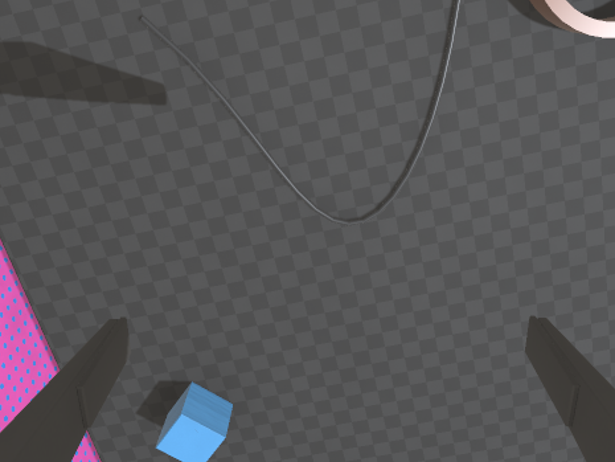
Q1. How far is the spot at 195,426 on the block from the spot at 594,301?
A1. 26.6 cm.

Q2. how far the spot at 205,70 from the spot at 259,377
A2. 20.4 cm.

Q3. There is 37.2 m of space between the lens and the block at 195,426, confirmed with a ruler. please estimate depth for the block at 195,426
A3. I think there's been a mix-up: it looks like 37.2 cm, not 37.2 m.

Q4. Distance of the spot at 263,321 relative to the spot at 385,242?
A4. 9.5 cm.

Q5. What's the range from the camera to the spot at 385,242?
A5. 35.4 cm.

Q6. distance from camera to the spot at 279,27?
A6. 30.7 cm.

